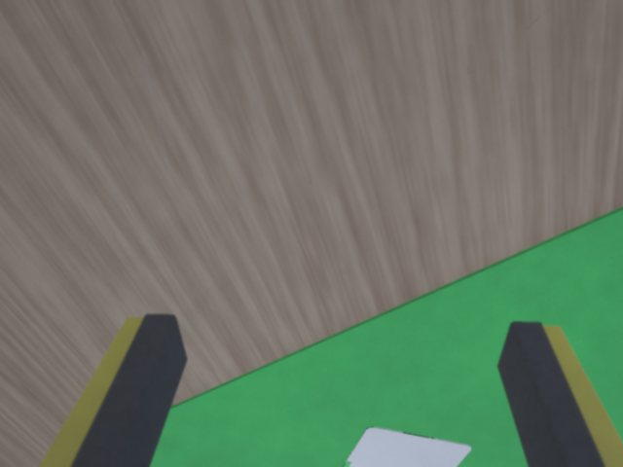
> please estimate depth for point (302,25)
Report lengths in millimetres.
122 mm, roughly.
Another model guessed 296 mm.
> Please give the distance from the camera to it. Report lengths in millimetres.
It's about 122 mm away.
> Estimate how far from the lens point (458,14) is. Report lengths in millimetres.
Close to 118 mm.
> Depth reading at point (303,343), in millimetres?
Looks like 191 mm.
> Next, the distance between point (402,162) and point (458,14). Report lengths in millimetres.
Estimated: 43 mm.
